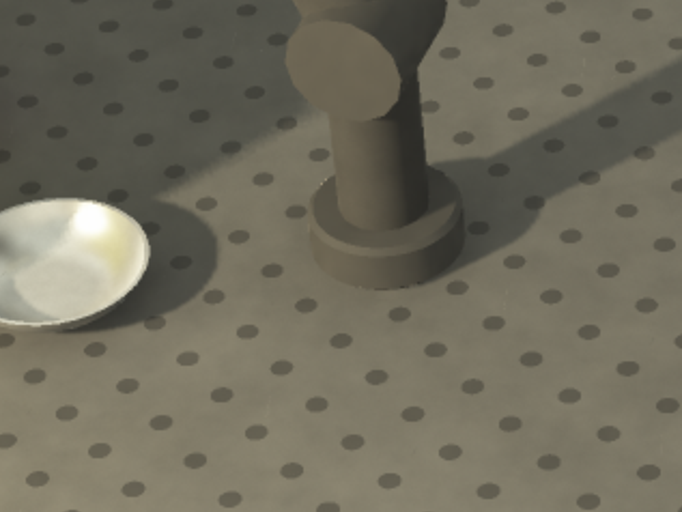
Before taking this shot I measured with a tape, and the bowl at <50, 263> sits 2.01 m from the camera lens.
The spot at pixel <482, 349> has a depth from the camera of 1.94 m.
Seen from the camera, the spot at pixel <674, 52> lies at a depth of 2.1 m.
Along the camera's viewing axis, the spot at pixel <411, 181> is 1.96 m out.
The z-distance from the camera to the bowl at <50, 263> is 2.01 m.
